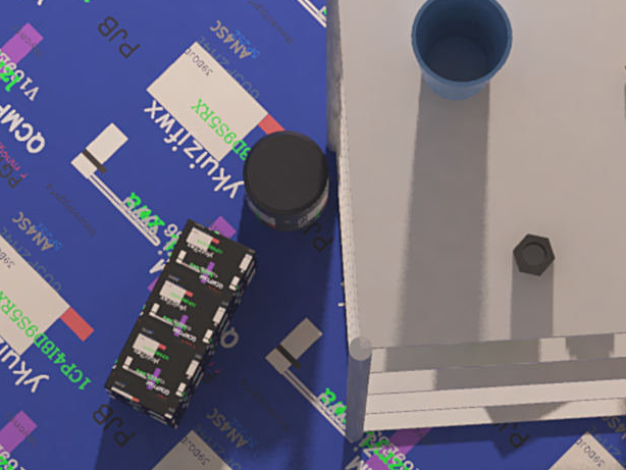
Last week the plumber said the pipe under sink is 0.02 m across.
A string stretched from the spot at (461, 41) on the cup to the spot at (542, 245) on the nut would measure 0.16 m.
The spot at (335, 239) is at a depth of 3.14 m.
